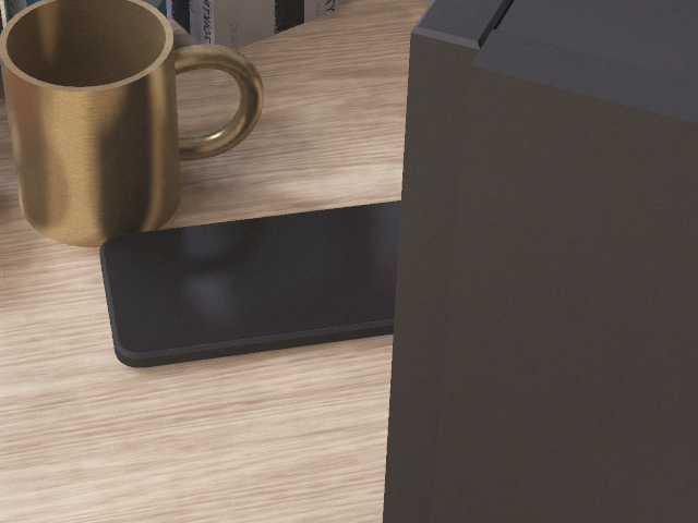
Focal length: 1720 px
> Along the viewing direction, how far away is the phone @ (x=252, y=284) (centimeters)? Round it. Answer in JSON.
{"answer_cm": 69}
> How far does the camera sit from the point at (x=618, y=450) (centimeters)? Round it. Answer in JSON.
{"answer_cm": 37}
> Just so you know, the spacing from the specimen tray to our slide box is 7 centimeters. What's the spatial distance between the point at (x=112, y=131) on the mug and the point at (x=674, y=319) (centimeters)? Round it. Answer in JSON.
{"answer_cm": 38}
